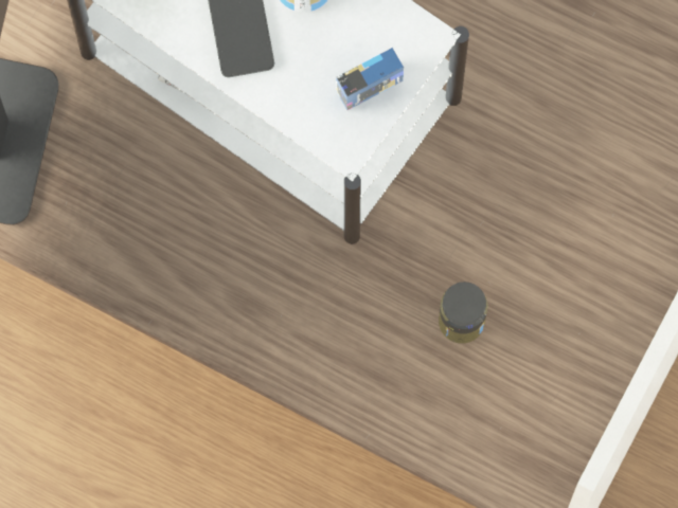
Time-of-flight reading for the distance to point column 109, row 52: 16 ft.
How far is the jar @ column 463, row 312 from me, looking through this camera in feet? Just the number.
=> 15.4
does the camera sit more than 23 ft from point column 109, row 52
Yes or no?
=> No
